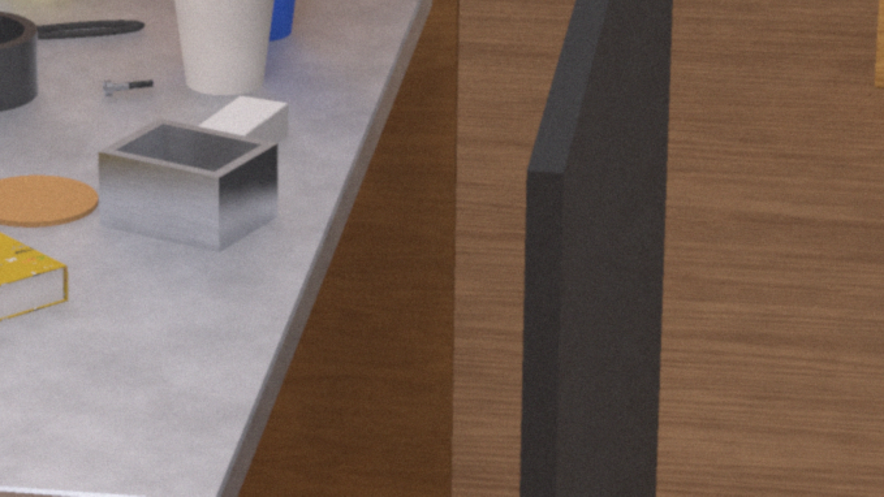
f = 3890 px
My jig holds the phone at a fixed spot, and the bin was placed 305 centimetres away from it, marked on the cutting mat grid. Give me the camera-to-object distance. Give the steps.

Distance from the camera ≈ 305.0 cm (your figure)
So the depth is 305.0 cm.
